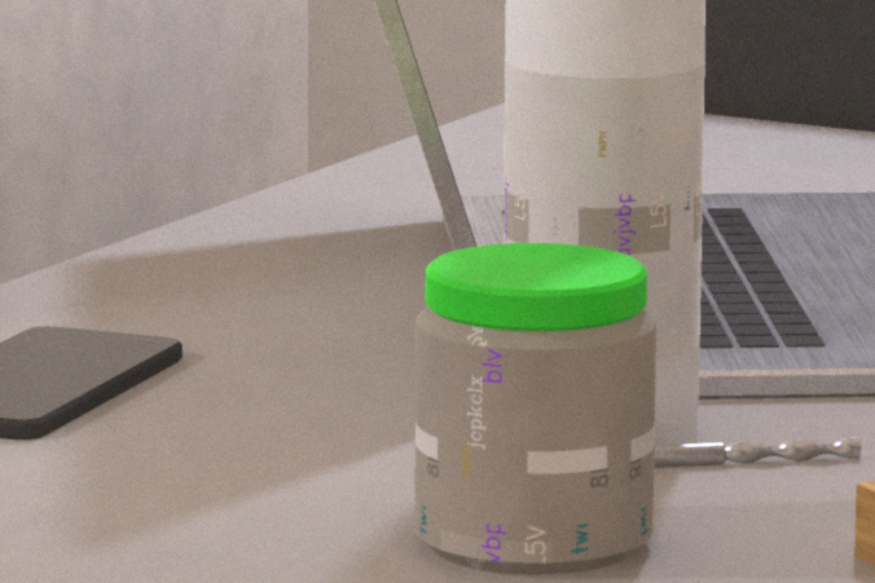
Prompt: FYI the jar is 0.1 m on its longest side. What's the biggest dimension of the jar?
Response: 0.1 m

